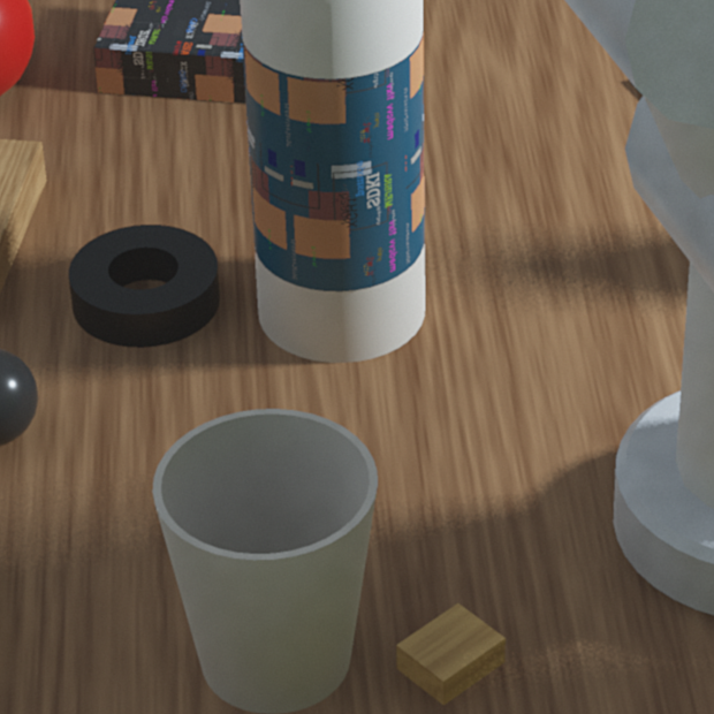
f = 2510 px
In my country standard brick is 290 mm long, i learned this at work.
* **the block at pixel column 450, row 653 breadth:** 36 mm
